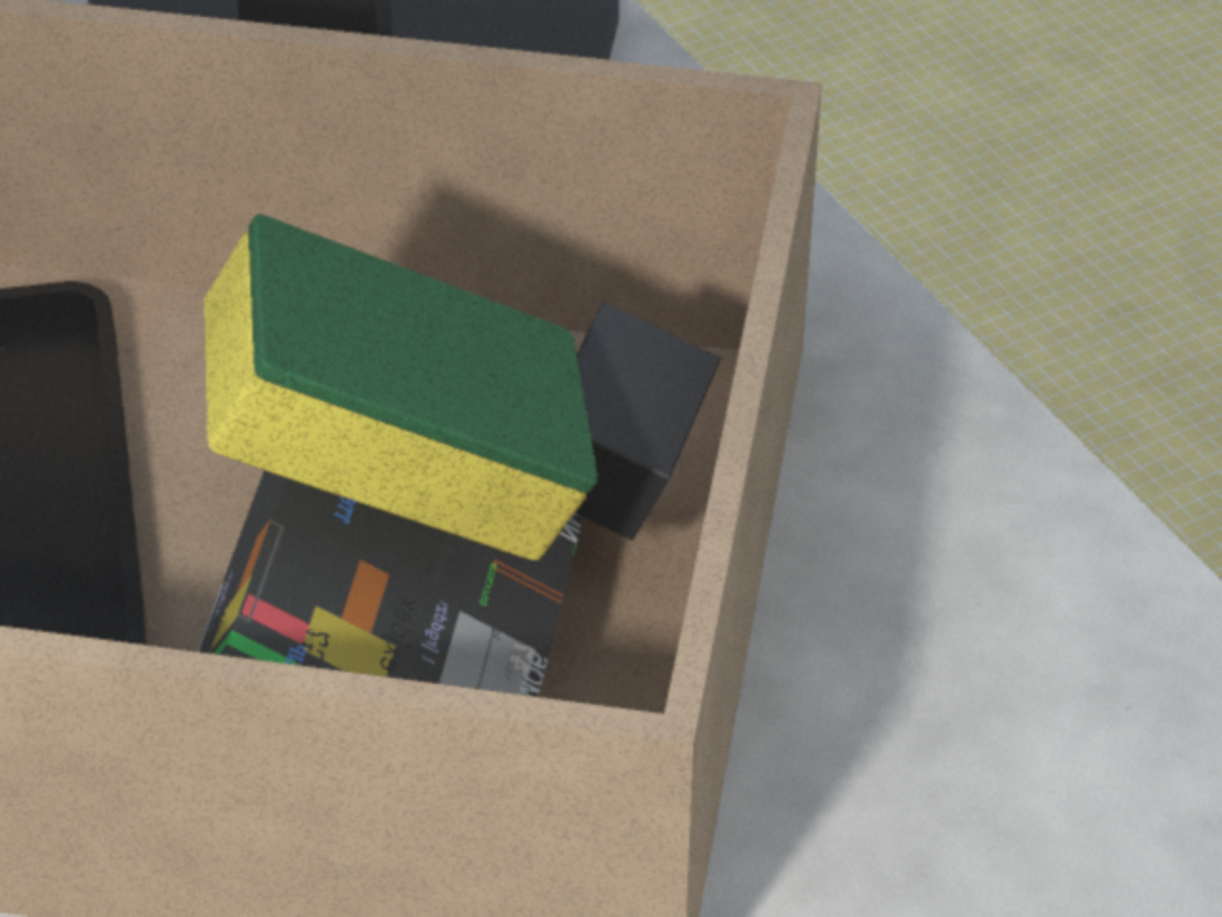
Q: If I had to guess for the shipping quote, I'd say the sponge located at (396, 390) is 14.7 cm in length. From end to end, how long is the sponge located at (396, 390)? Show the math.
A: Depth ≈ 86.9 cm
Endpoints: (205, 320), (594, 467)
Size in the image = √((594 − 205)² + (467 − 320)²) = 416 px
Focal length ≈ 2910 px
Physical size = depth × size in the image ÷ focal length = 86.9 × 416 ÷ 2910 = 12.4 cm
